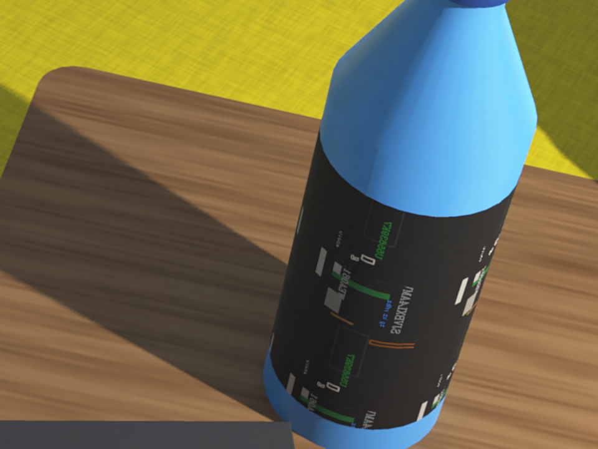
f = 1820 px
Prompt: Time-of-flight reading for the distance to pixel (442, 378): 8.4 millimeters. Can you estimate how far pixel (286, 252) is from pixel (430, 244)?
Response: 151 millimeters

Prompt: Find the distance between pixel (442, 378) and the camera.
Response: That 8.4 millimeters doesn't fit this picture. I'd estimate 647 millimeters.

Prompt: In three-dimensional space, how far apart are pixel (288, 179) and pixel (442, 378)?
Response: 146 millimeters

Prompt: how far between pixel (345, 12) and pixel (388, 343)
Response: 274 millimeters

